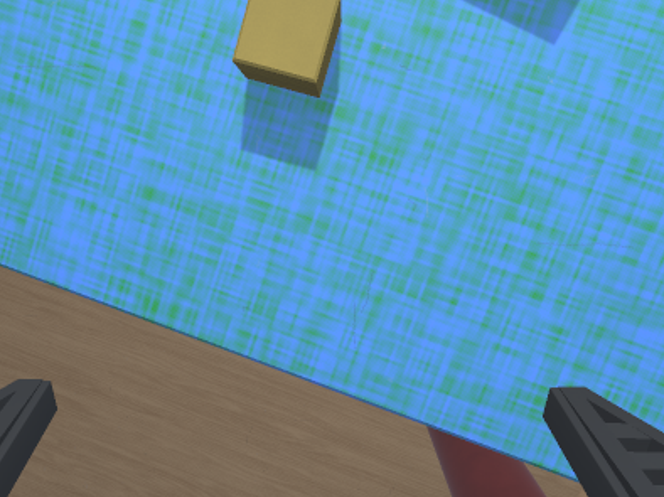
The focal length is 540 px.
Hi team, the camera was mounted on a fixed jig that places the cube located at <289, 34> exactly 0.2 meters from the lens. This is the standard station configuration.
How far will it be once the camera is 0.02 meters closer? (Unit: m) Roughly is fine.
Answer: Going by the figure you gave, it's 0.18 meters.
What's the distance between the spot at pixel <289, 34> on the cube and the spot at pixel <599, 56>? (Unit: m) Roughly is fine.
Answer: Straight line: 0.13 meters.
